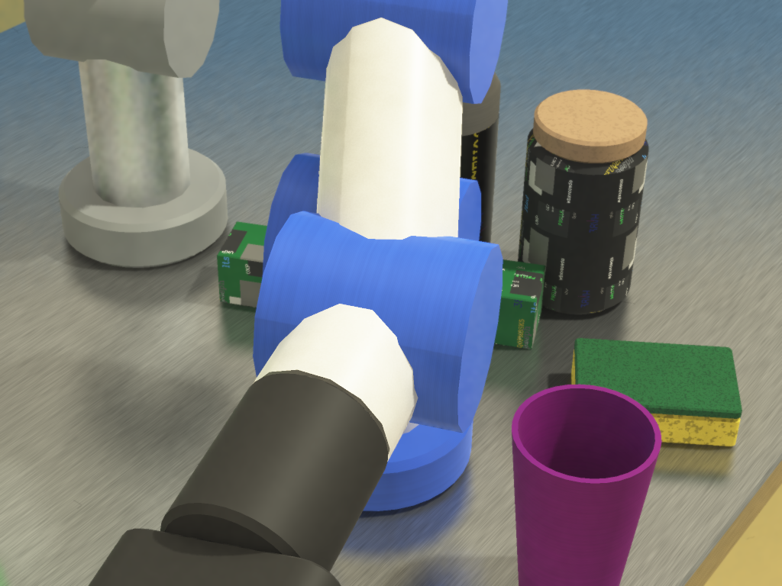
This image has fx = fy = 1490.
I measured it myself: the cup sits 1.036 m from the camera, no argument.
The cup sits 1.036 m from the camera.
